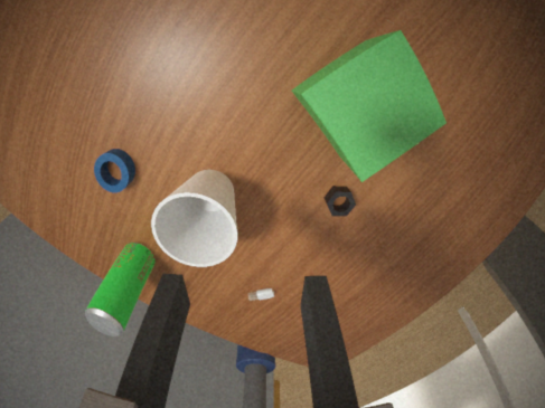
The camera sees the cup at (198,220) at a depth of 28.1cm.
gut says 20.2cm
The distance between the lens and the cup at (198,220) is 28.1cm.
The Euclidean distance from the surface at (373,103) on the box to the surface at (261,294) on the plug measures 30.2cm.
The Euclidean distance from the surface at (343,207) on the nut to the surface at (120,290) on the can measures 28.8cm.
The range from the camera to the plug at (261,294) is 36.3cm.
